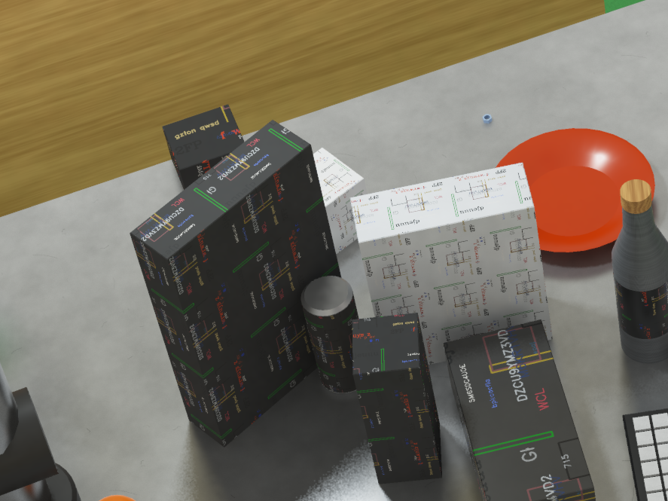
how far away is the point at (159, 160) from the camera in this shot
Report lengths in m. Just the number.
3.36
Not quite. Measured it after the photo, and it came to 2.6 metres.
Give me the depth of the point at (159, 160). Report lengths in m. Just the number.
2.6
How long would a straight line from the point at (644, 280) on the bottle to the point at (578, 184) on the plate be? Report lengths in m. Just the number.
0.23
